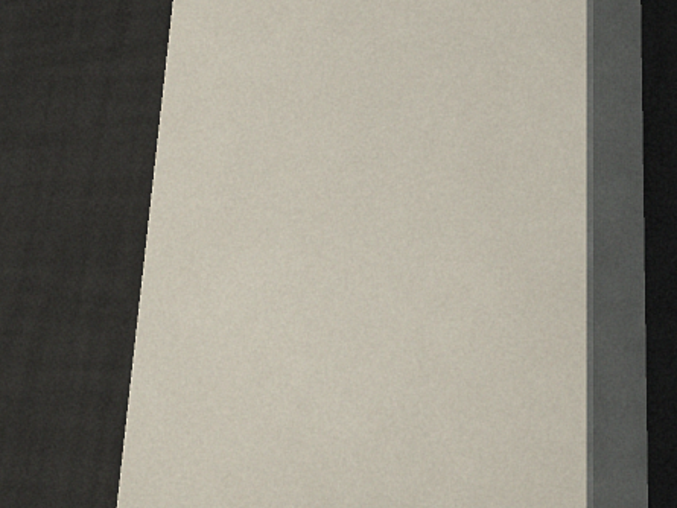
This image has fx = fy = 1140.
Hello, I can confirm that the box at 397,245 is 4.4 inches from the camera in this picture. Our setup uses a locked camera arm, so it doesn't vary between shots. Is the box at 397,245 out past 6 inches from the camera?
no
